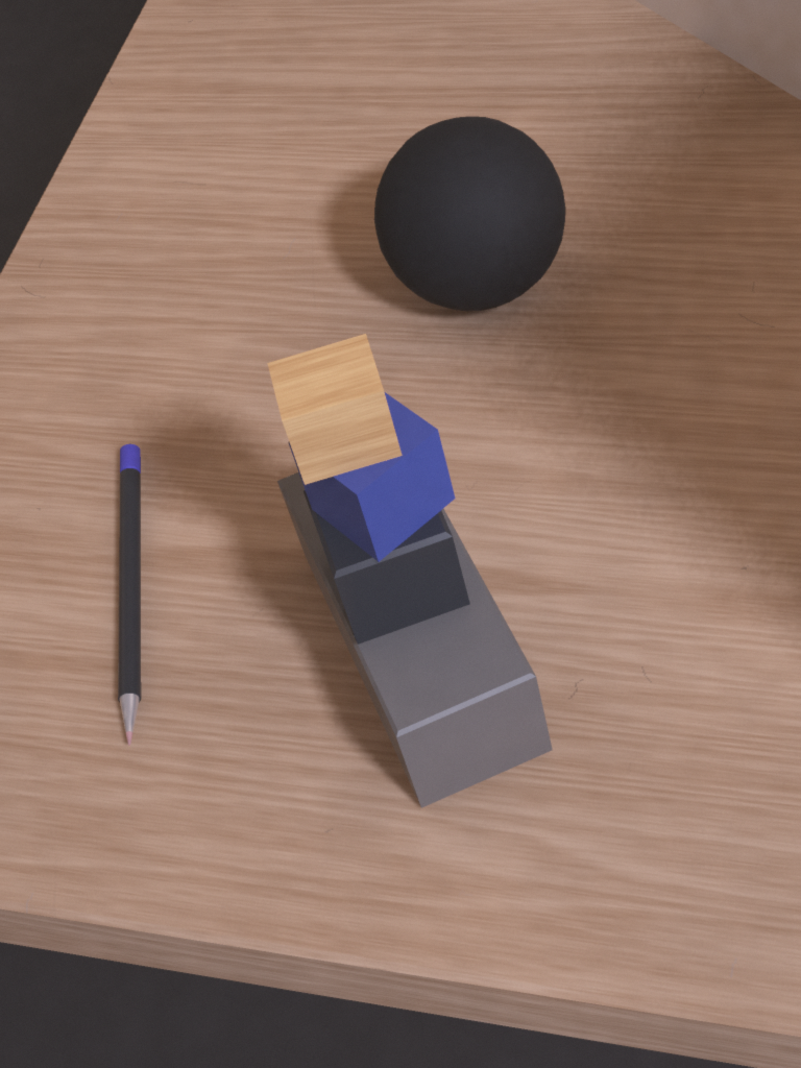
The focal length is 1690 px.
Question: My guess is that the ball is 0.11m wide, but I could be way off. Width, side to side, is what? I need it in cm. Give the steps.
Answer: Depth: about 57.8 cm
Opposite edges: (384, 171), (555, 256)
Size in pixels = sqrt((555 - 384)^2 + (256 - 171)^2) = 191 px
Actual size = depth * size in pixels / focal length = 57.8 * 191 / 1690 = 6.5 cm
